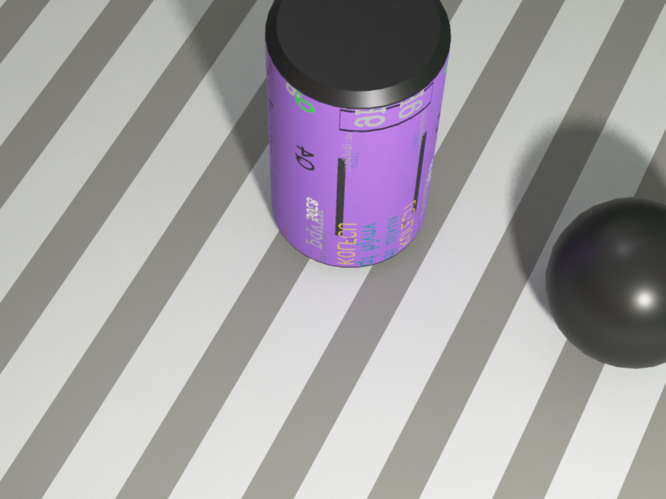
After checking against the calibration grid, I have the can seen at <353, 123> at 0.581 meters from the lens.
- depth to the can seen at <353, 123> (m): 0.581
